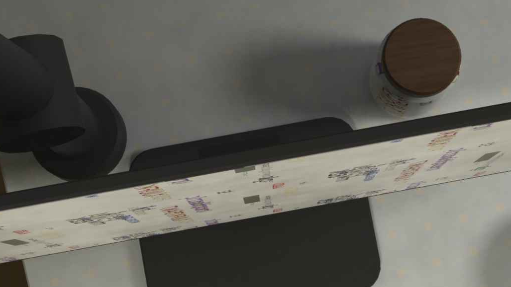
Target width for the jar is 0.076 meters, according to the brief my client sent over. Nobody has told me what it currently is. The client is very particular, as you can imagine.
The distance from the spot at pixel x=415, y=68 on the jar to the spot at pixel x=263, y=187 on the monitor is 0.261 meters.
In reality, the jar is 0.074 meters wide.
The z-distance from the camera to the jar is 0.852 meters.
